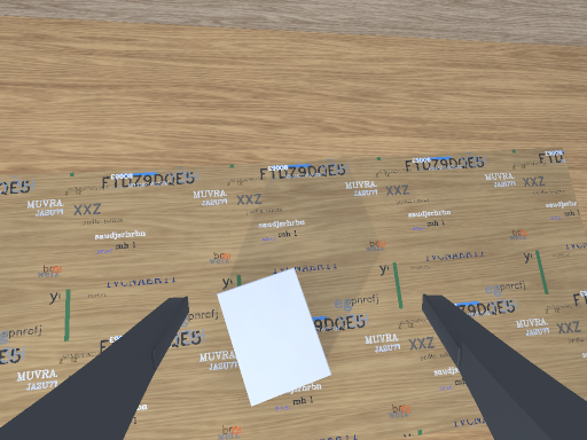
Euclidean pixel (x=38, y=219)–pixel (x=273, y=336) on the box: 24.4cm
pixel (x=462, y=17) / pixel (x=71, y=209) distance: 141.2cm
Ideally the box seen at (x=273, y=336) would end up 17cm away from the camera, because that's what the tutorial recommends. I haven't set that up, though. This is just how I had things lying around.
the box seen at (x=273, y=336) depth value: 32.7cm
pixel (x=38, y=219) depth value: 37.8cm
